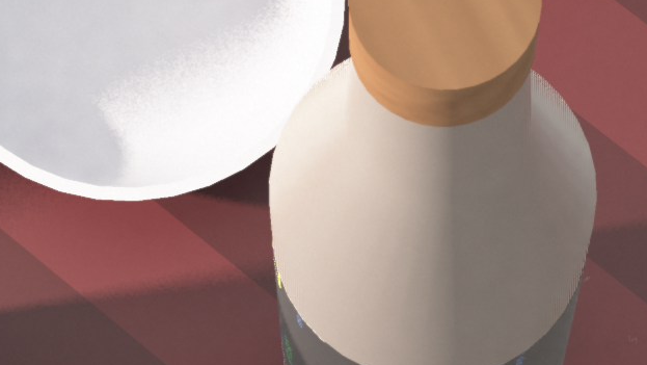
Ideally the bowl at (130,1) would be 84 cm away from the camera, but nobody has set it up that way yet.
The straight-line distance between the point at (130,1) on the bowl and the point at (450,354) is 19 cm.
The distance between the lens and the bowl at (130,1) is 74 cm.
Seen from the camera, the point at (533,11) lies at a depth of 49 cm.
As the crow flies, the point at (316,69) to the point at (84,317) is 8 cm.
